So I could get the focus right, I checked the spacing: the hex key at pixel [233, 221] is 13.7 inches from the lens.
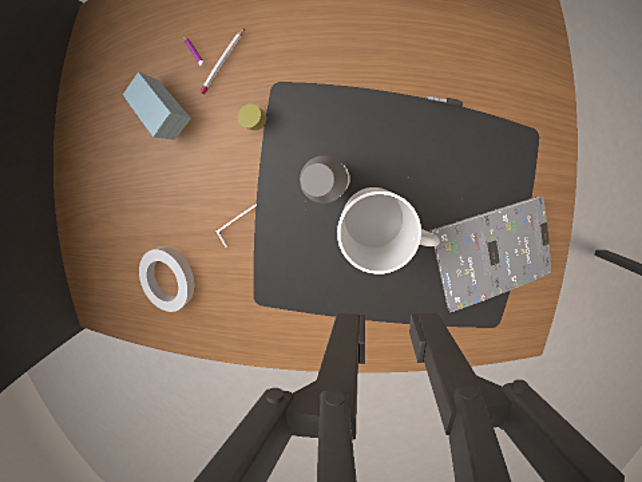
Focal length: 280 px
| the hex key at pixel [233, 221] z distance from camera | 13.7 inches |
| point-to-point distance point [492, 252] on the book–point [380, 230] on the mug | 5.8 inches |
